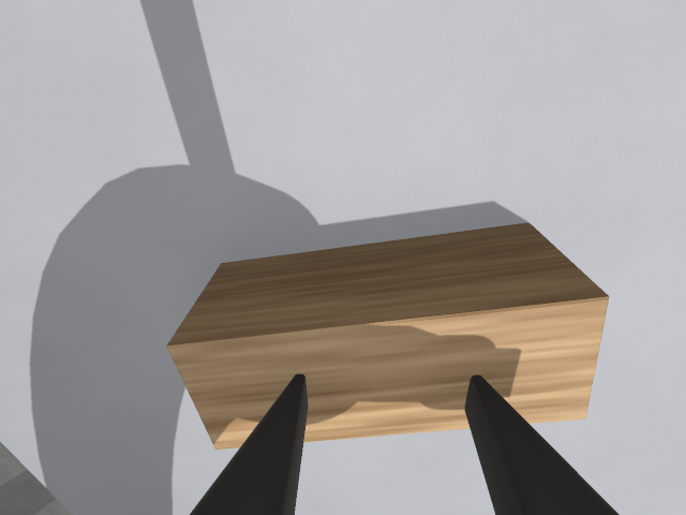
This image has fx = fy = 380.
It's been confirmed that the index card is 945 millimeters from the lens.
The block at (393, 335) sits 111 millimeters from the camera.
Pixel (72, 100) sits 136 millimeters from the camera.
